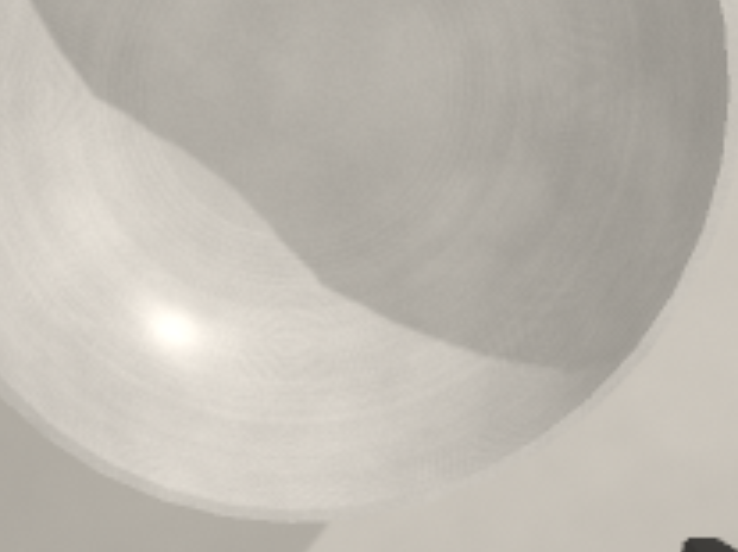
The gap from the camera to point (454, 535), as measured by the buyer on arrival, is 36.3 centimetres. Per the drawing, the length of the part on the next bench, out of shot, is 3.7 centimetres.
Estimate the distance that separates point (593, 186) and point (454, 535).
~10.6 centimetres.
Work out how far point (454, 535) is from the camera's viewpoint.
36.3 centimetres.
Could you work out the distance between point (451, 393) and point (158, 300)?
~7.1 centimetres.
